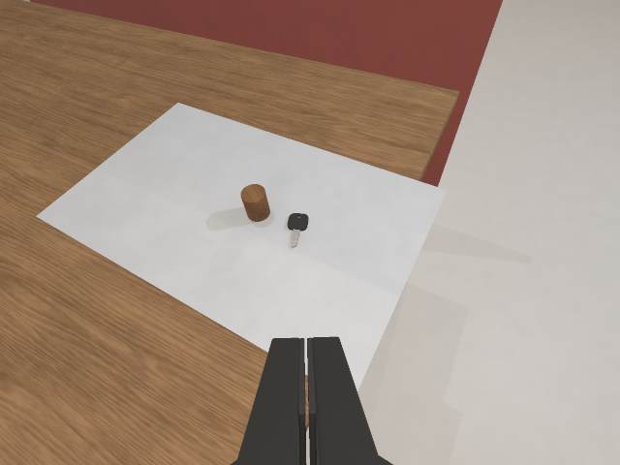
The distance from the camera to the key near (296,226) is 41 centimetres.
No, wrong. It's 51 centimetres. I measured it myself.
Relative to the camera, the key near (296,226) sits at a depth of 51 centimetres.
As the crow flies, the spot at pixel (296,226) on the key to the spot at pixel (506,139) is 179 centimetres.
